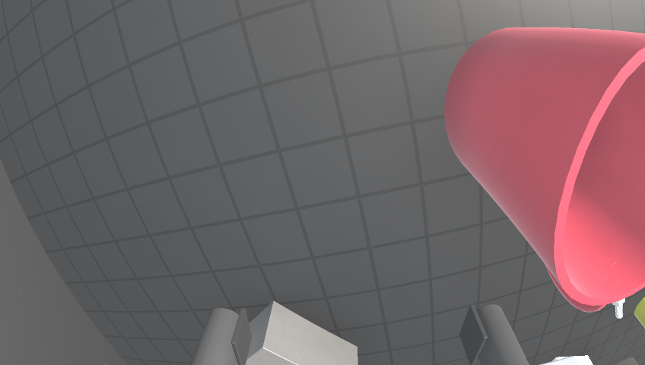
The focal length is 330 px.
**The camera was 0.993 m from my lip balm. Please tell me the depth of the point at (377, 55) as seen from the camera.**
0.139 m.

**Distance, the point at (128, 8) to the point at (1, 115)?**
0.144 m.

